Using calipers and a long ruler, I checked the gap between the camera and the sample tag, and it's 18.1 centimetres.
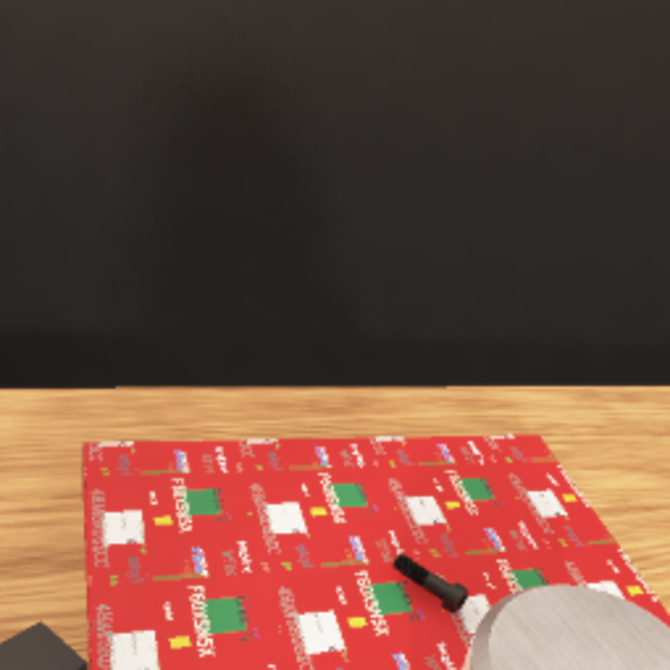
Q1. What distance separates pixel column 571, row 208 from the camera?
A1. Roughly 92.8 centimetres

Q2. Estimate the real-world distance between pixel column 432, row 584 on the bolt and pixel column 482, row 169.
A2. Roughly 60.5 centimetres

